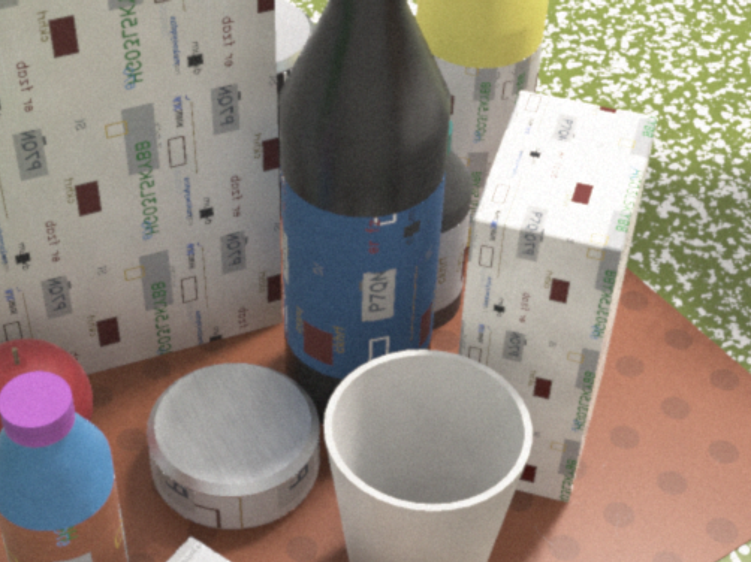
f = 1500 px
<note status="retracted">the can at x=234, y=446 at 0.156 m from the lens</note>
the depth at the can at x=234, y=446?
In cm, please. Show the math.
Real size: about 8.2 cm
Opposite edges: (148, 446), (317, 446)
Apparent size = 317 - 148 = 169 px
Depth = focal length * real size / apparent size = 1500 * 8.2 / 169 = 72.8 cm
